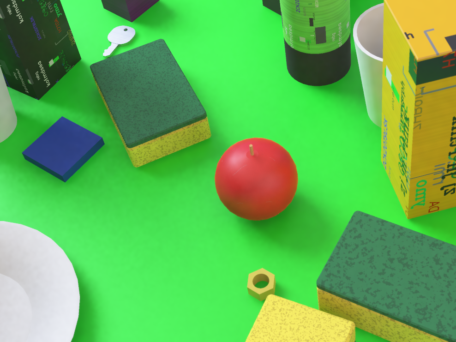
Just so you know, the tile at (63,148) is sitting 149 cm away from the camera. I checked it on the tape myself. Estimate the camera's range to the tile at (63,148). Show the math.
Depth ≈ 149.0 cm (given)
There's nothing to calculate: the depth is 149.0 cm.
